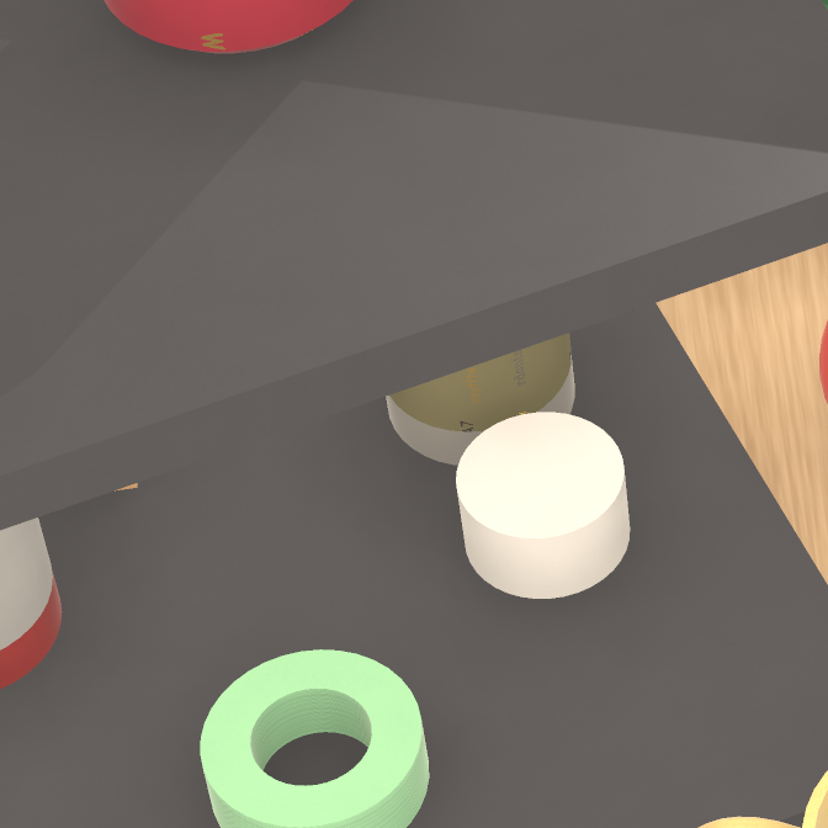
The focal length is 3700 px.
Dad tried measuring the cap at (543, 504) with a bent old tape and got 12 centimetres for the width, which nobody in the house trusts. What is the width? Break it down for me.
Depth: about 101.5 cm
Endpoints: (460, 517), (626, 493)
Size in the image = sqrt((626 - 460)^2 + (517 - 493)^2) = 168 px
Real size = depth * size in the image / focal length = 101.5 * 168 / 3700 = 4.6 cm
